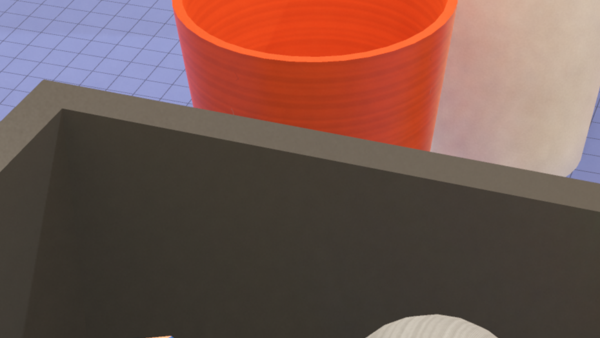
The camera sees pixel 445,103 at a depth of 563 mm.
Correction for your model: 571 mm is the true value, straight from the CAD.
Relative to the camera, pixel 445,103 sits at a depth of 571 mm.
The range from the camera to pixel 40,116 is 395 mm.
